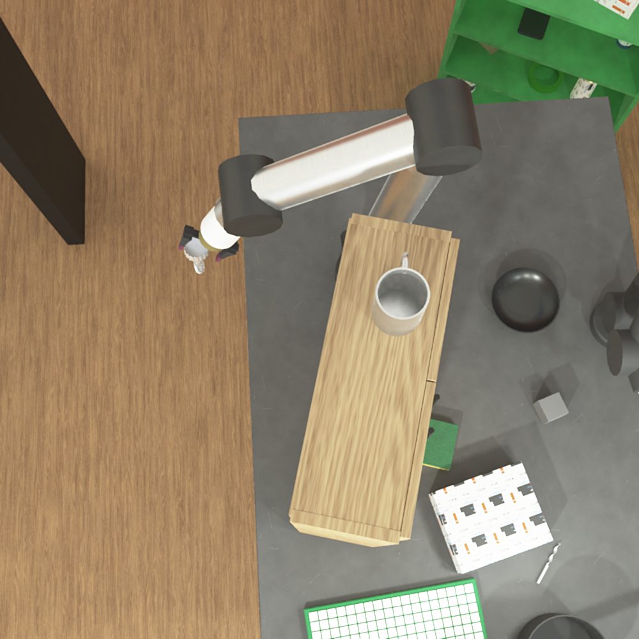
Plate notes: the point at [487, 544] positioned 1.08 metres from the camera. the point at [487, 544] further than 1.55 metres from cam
no
